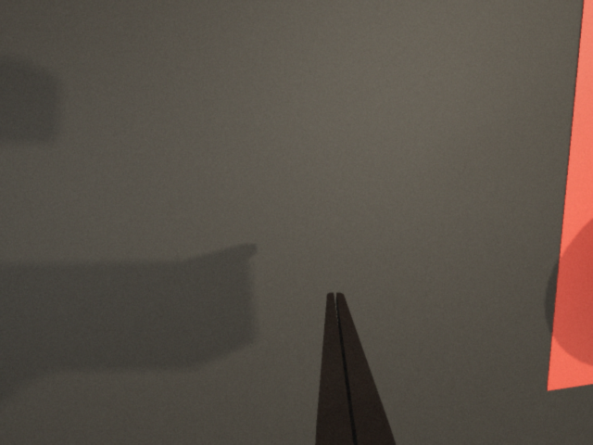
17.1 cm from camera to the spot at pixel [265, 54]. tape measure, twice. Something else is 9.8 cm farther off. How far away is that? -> 26.9 cm
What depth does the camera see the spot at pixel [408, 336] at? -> around 23.7 cm
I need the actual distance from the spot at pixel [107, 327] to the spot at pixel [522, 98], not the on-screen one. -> around 24 cm
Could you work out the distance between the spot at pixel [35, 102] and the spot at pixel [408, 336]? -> around 22.1 cm
